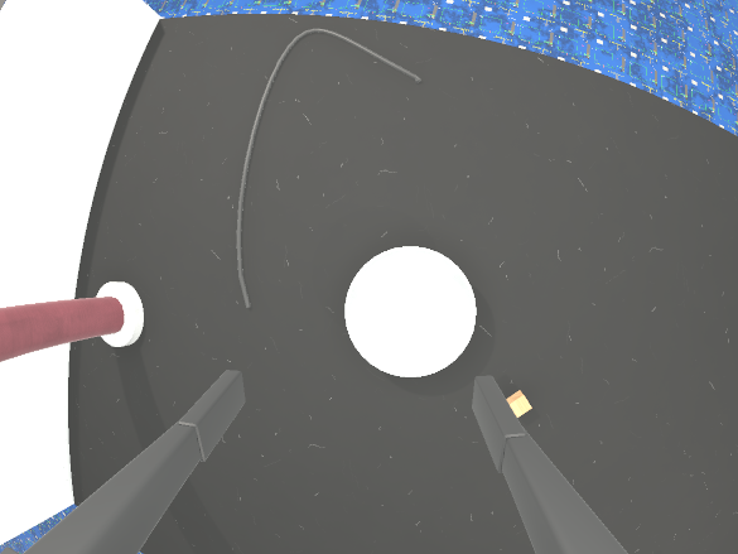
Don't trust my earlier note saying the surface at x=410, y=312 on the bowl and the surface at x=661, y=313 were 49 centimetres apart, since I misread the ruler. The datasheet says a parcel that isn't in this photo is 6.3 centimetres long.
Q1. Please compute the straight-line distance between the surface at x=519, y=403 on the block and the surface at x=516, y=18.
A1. 150.1 centimetres.

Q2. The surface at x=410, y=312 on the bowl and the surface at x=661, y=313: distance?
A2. 29.5 centimetres.

